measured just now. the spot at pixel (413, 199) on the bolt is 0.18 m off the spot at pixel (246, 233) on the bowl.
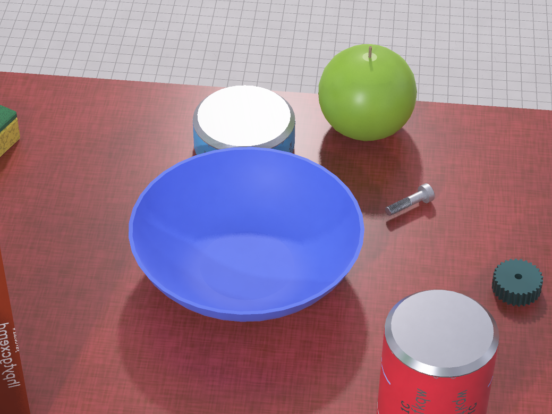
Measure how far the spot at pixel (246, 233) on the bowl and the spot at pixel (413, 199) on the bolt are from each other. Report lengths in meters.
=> 0.18 m
